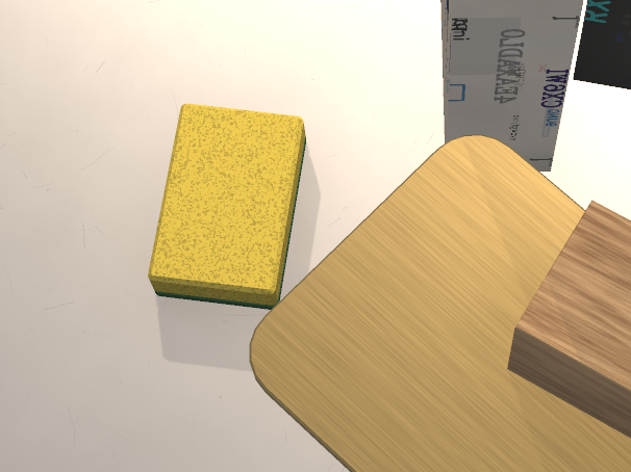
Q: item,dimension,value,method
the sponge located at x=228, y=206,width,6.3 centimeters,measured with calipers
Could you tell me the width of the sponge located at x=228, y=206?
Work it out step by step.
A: True span = 6.3 cm (given)
Answer: 6.3 cm
